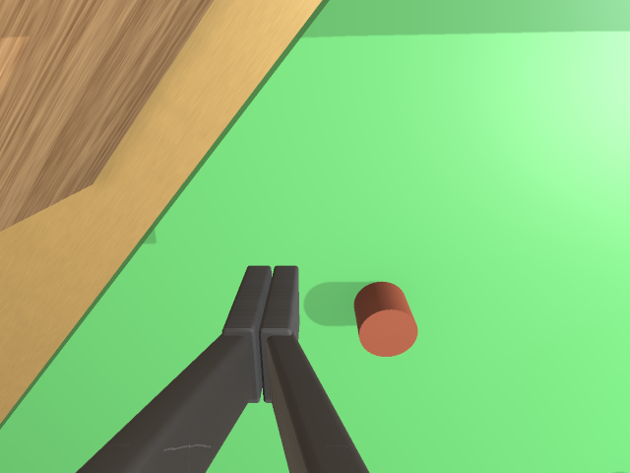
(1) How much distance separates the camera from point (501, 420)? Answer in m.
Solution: 0.202
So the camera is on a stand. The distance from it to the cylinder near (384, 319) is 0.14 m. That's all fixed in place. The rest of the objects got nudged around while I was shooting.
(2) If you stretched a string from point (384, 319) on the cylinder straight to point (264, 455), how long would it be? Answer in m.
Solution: 0.121
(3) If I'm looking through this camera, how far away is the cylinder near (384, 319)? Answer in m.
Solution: 0.14
